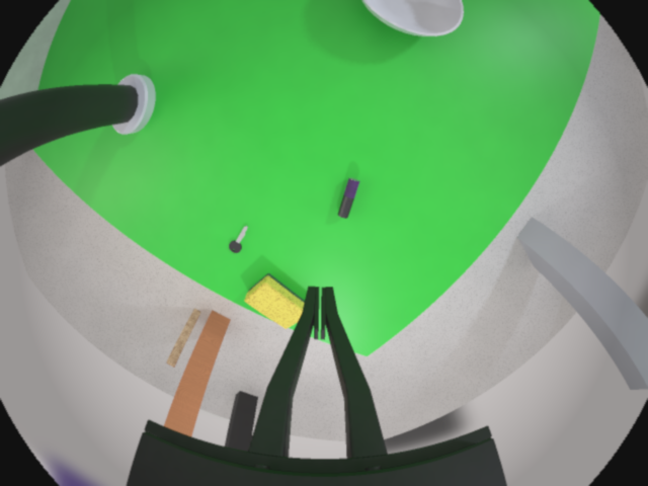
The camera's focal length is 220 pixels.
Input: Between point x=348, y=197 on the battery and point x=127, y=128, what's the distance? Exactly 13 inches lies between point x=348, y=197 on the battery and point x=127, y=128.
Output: The stated value is 13 inches.
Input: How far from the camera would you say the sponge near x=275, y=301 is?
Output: The depth is 12.9 inches.
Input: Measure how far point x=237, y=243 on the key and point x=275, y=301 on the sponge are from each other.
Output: Straight line: 4.1 inches.
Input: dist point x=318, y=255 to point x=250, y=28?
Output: Straight line: 12.7 inches.
